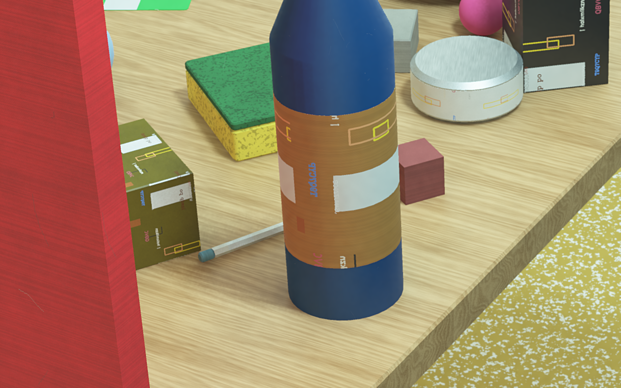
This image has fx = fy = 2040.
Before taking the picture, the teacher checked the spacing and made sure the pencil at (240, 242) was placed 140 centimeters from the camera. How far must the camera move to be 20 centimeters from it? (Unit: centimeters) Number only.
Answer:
120
